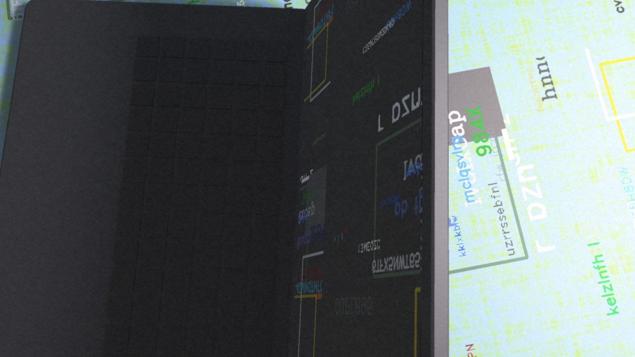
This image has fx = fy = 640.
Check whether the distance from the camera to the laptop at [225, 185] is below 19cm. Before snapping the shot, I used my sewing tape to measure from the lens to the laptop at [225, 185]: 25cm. no
